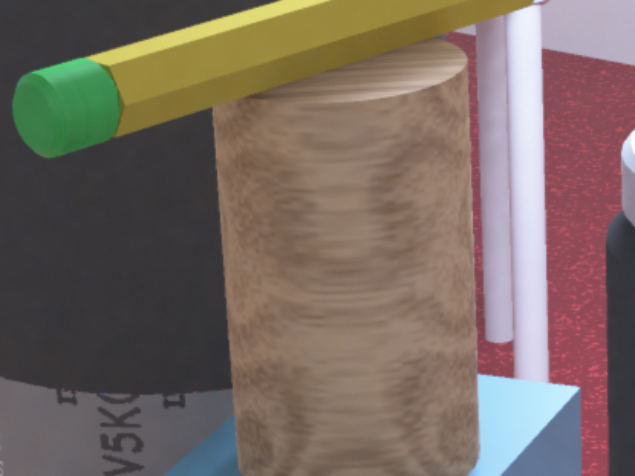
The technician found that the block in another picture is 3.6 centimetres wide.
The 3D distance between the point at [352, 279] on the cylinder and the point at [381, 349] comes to 1 centimetre.
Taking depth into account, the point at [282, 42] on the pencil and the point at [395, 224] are 2.6 centimetres apart.
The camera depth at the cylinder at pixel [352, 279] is 31.7 centimetres.
